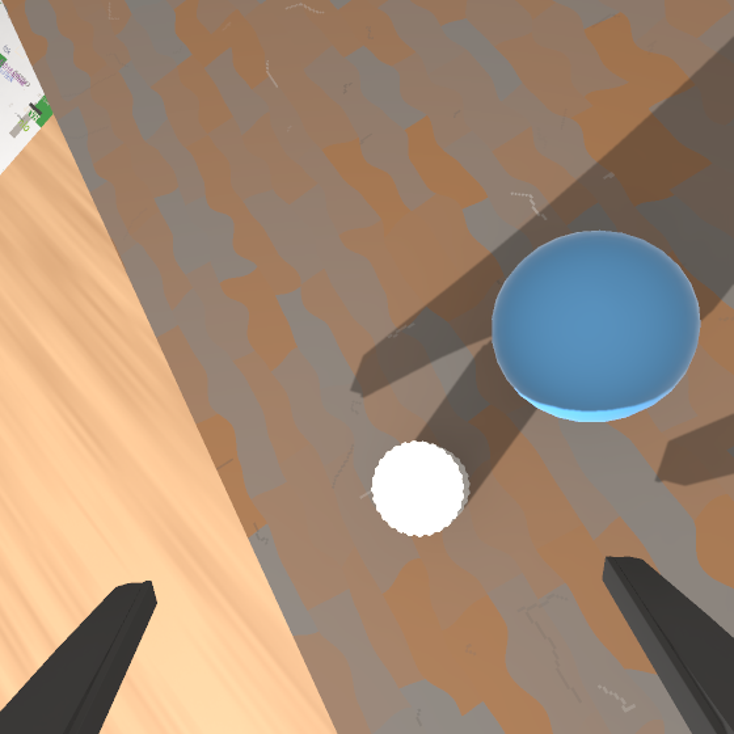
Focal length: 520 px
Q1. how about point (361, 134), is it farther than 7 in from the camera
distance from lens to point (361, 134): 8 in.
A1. Yep.

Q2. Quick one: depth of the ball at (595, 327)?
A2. The ball at (595, 327) sits 4.7 in from the camera.

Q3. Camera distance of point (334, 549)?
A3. In camera coordinates, point (334, 549) has a depth of 6.9 in.

